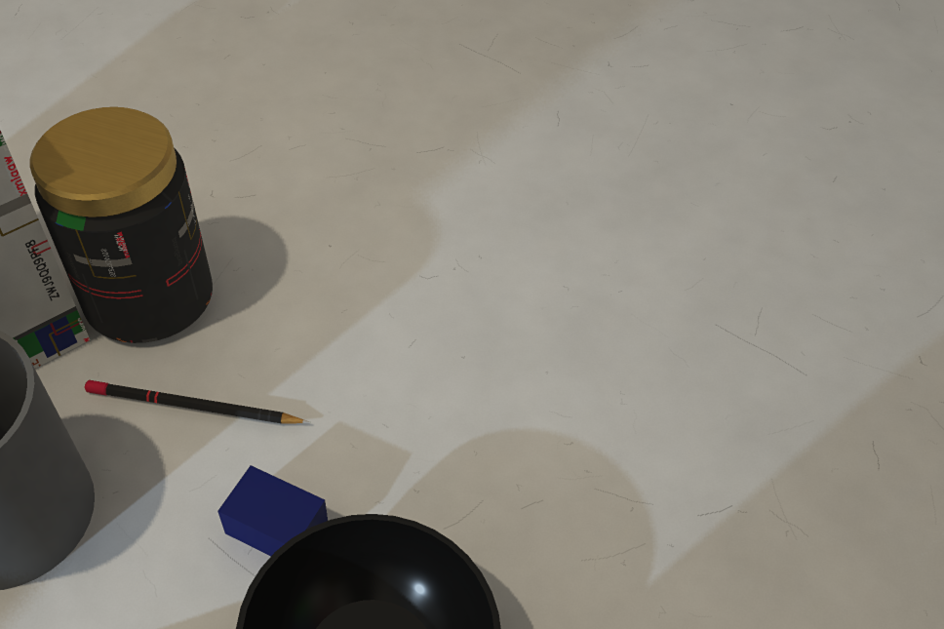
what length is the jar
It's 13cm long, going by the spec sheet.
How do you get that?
True span = 13.0 cm (given)
So the length is 13.0 cm.
